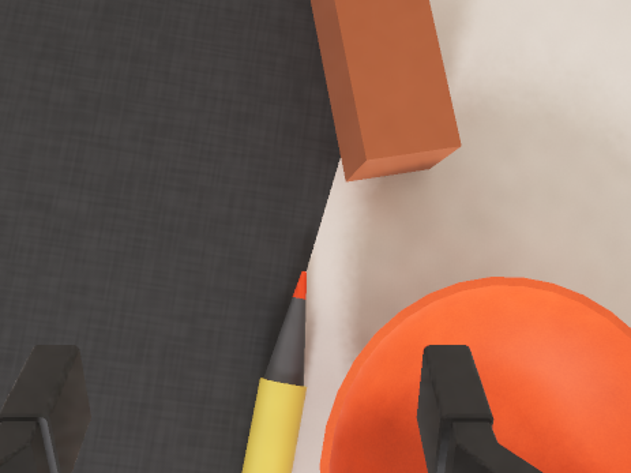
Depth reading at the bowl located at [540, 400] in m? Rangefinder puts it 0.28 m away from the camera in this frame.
0.28 m
